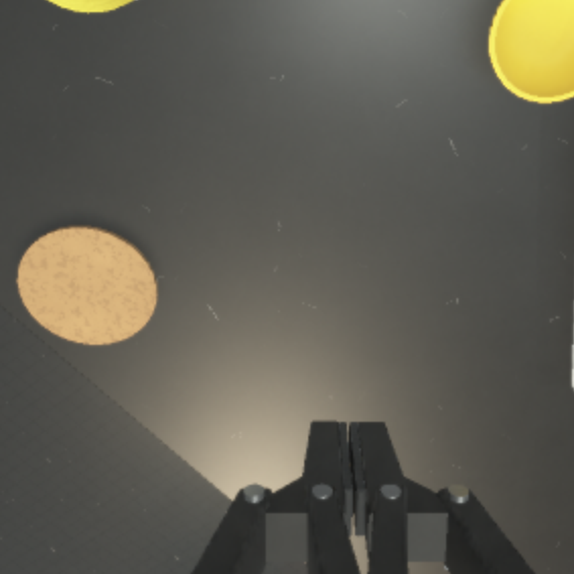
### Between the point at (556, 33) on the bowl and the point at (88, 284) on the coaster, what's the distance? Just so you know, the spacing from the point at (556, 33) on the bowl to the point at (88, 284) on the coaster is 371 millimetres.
371 millimetres

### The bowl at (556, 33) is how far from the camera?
389 millimetres

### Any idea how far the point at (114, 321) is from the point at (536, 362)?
341 millimetres

